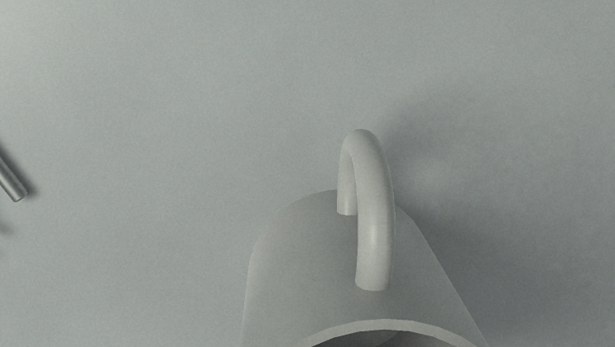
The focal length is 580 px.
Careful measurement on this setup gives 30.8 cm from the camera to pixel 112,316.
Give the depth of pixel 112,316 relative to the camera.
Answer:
30.8 cm
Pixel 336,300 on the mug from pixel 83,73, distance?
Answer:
Approximately 16.6 cm
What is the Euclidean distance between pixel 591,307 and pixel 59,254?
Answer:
Approximately 28.5 cm
